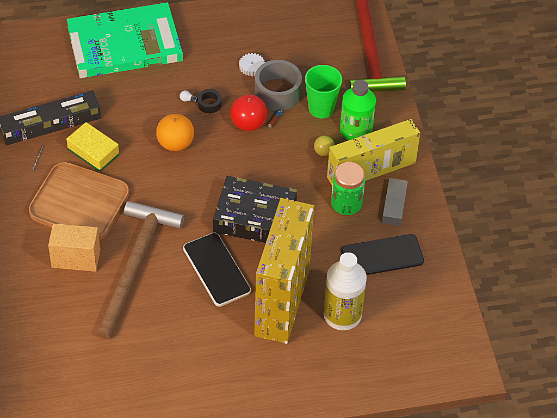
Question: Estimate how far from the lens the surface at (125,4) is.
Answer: 4.4 m

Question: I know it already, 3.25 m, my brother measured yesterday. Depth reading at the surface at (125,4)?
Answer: 3.25 m

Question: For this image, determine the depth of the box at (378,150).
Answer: 2.25 m

